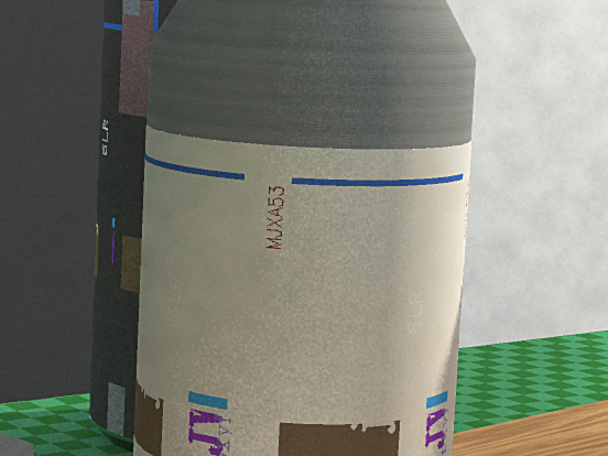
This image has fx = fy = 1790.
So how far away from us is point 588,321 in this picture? About 127.3in.
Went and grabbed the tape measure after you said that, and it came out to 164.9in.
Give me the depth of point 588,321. 164.9in.
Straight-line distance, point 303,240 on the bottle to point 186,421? About 2.1in.
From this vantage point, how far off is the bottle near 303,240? About 15.9in.
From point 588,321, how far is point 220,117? About 151.6in.
